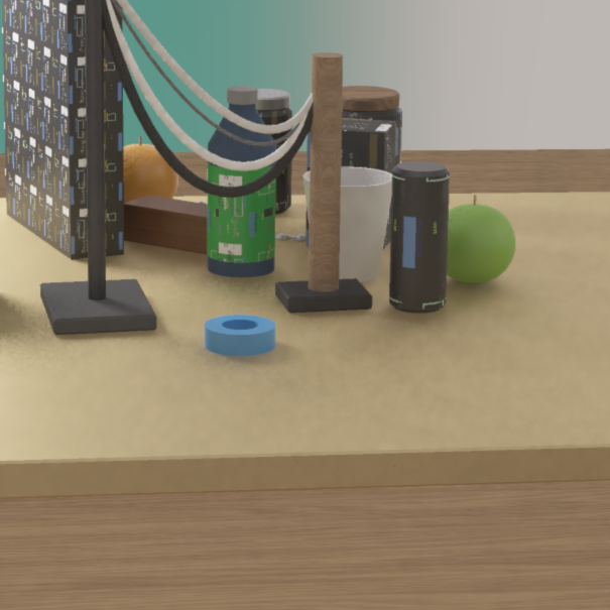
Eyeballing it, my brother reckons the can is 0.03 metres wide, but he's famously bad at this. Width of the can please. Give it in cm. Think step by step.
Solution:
Distance ~ 198.5 cm
Endpoints: (390, 236), (446, 238)
Apparent size = sqrt((446 - 390)**2 + (238 - 236)**2) = 56 px
Focal length ~ 2160 px
Real size = distance * apparent size / focal length = 198.5 * 56 / 2160 = 5.1 cm
